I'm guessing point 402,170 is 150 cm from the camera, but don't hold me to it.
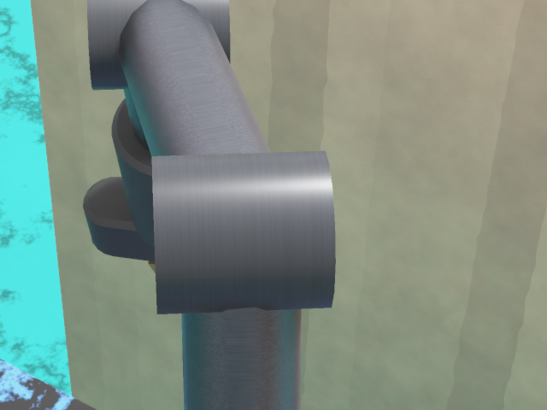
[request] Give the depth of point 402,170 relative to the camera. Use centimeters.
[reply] ~110.4 centimetres.
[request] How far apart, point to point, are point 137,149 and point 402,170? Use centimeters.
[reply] ~35.7 centimetres.
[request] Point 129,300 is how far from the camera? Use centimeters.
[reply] ~139.6 centimetres.
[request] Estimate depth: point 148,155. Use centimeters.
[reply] ~77.8 centimetres.
